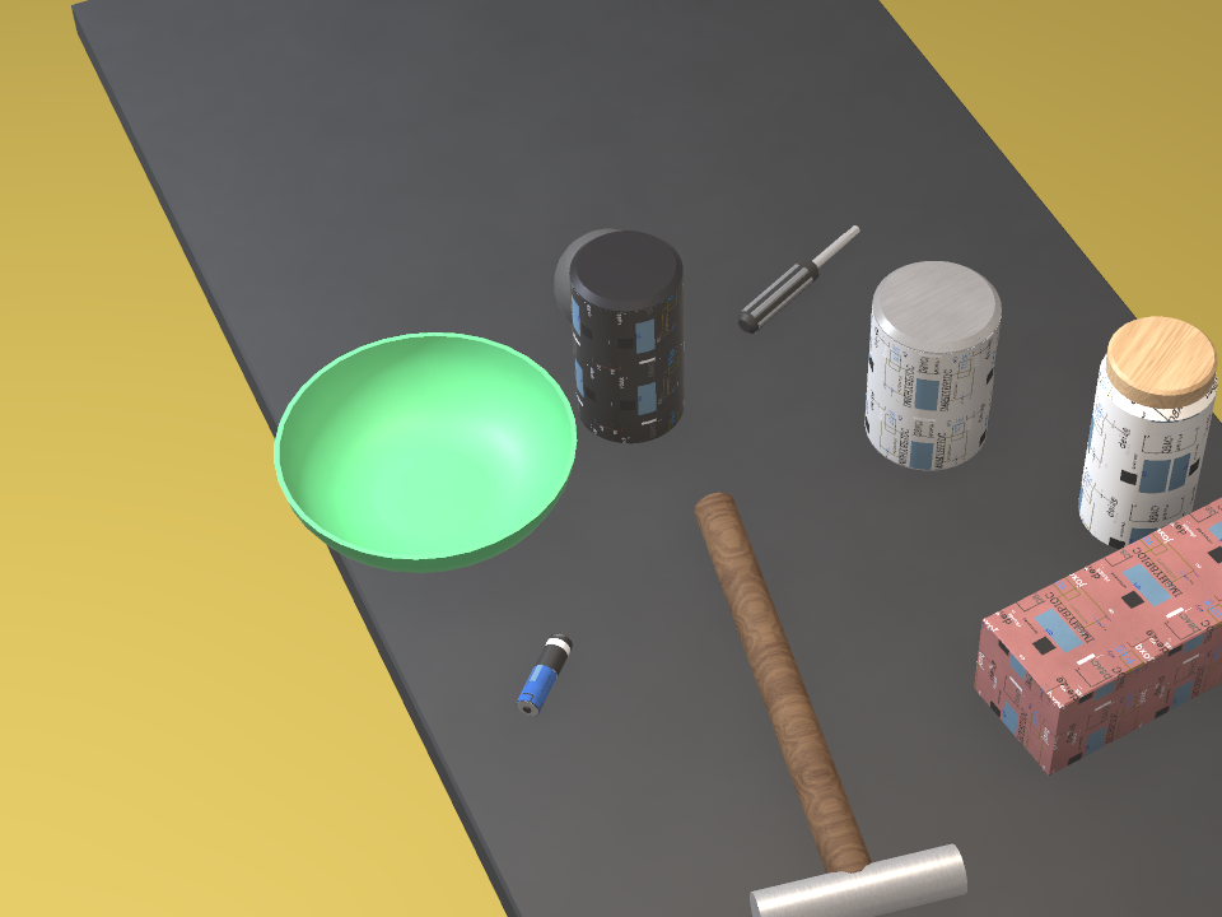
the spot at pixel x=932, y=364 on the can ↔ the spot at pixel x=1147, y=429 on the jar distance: 0.4 feet
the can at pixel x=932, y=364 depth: 5 feet
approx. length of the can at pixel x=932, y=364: 0.4 feet
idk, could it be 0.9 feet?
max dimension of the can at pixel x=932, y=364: 0.4 feet
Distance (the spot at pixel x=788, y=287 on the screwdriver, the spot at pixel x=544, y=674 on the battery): 1.1 feet
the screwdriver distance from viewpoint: 5.5 feet
